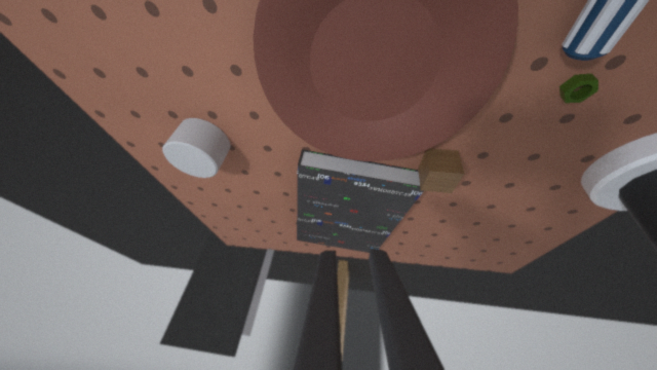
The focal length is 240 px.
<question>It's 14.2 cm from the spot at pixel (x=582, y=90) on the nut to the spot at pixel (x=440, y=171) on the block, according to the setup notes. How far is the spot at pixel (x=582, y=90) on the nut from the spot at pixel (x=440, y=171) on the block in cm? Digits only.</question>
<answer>14.2</answer>
